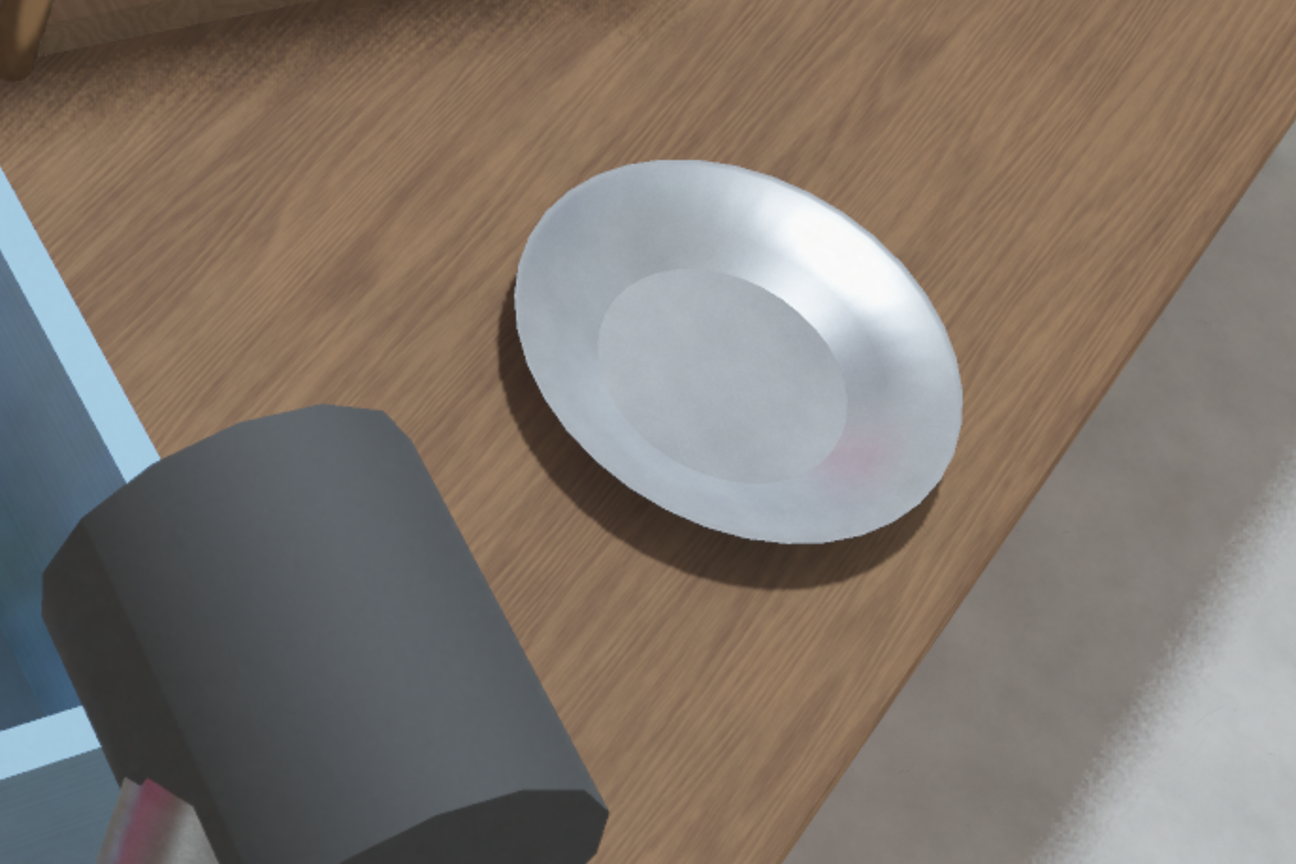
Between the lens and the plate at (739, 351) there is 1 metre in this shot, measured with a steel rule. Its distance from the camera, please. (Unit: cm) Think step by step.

Distance ≈ 100.0 cm (your figure)
So the depth is 100.0 cm.
